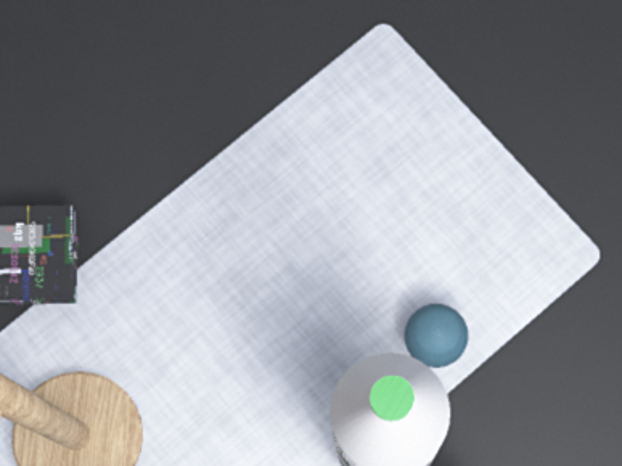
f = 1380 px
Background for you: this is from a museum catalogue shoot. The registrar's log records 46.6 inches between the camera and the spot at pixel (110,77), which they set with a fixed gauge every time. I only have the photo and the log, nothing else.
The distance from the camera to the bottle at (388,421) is 33 inches.
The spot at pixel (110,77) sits 46.6 inches from the camera.
